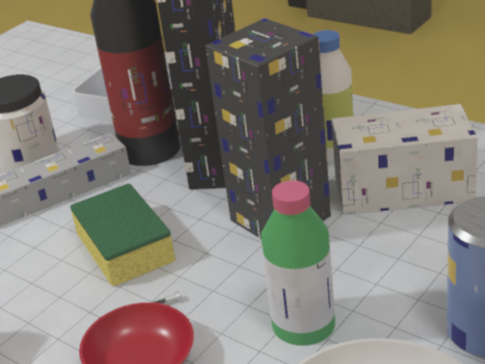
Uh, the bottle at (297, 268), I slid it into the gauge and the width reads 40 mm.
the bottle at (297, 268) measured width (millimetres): 40
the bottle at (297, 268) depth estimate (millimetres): 530
